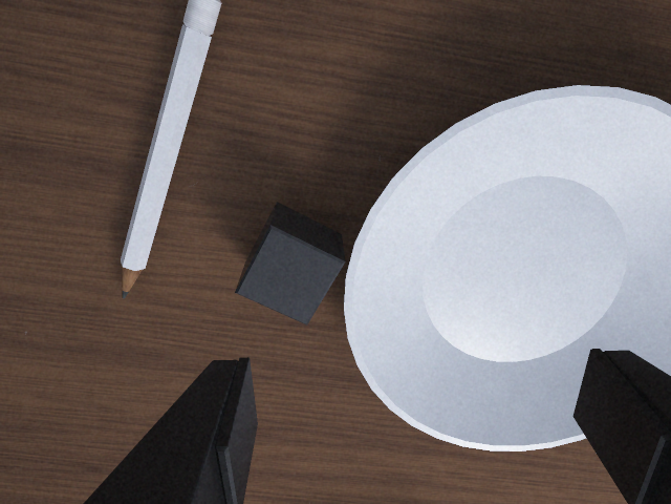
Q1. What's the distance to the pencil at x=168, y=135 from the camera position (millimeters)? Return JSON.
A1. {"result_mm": 155}

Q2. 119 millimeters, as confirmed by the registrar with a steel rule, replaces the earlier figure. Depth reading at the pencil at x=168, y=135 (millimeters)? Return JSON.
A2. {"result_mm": 119}

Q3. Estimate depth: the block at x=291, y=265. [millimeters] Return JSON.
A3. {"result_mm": 118}

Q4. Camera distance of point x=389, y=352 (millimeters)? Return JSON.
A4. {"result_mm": 140}

